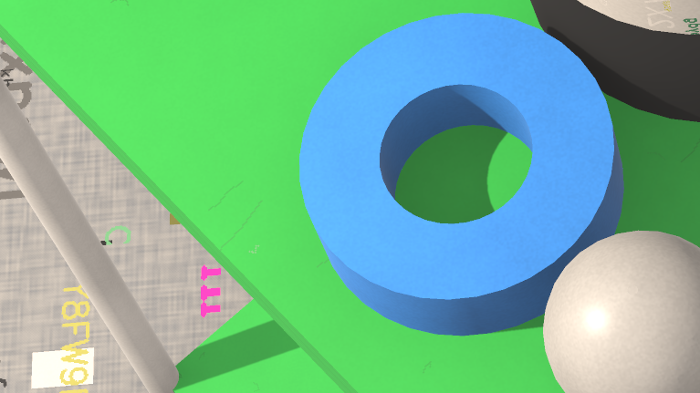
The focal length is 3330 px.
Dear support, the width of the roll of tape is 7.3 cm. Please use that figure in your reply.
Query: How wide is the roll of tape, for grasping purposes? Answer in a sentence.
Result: The answer is 7.3 cm.
